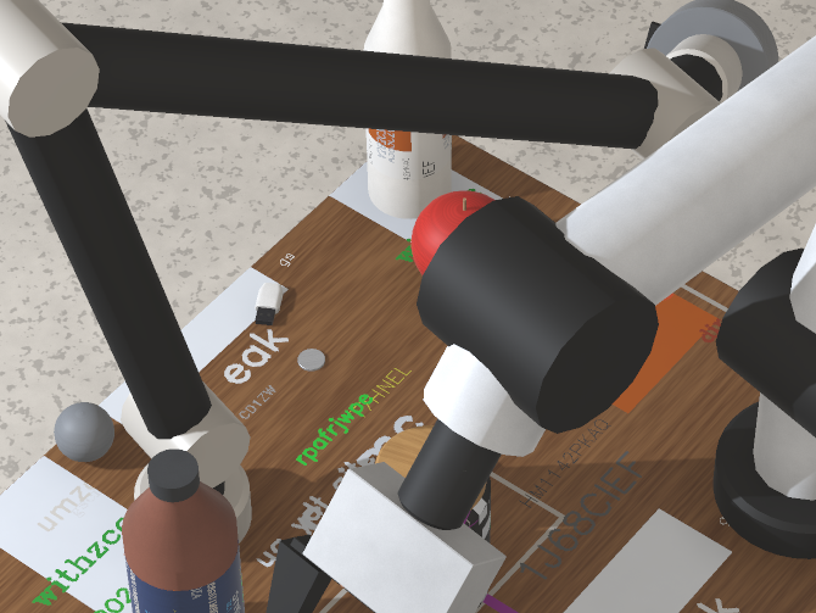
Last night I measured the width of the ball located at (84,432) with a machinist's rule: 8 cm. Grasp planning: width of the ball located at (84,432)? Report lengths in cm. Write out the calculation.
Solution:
Actual size ≈ 8.0 cm (from the question)
Answer: 8.0 cm
